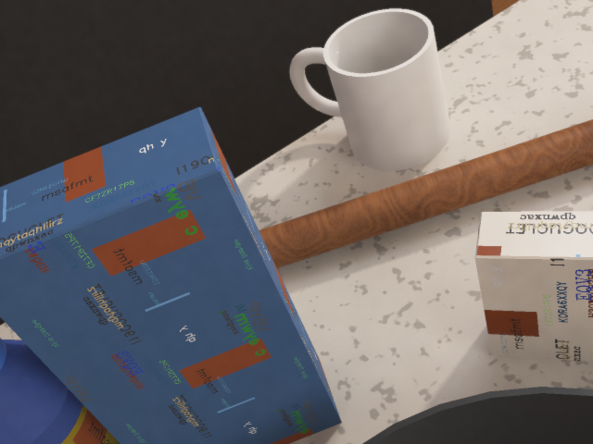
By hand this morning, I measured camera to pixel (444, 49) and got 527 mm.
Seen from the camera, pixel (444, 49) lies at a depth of 527 mm.
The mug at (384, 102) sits 421 mm from the camera.
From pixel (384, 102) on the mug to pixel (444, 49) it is 130 mm.
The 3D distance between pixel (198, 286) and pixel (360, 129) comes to 204 mm.
